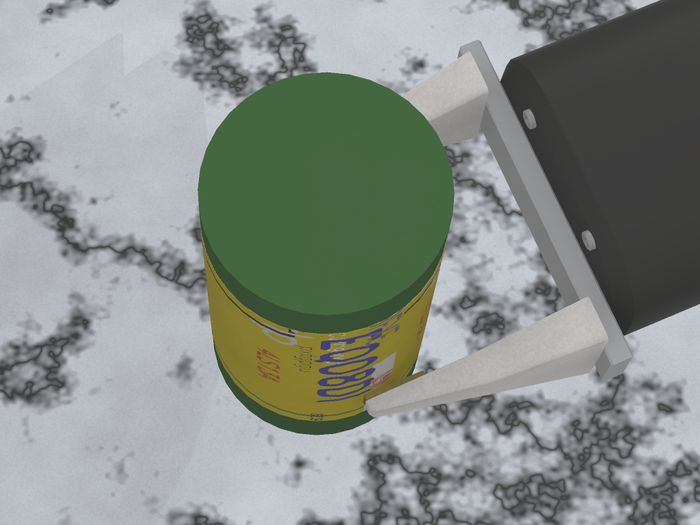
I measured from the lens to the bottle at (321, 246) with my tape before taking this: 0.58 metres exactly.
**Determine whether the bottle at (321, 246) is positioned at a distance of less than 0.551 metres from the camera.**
no

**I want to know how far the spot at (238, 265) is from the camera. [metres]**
0.578

